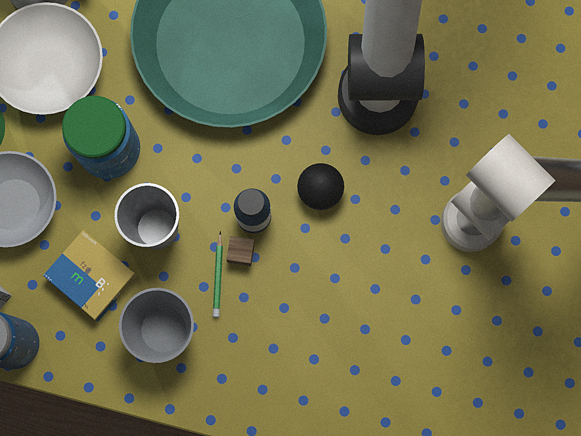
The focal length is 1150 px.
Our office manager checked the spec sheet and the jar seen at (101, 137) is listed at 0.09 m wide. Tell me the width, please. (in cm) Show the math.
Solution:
Physical size = 9.0 cm (as stated)
No estimate is needed, so the answer is 9.0 cm.
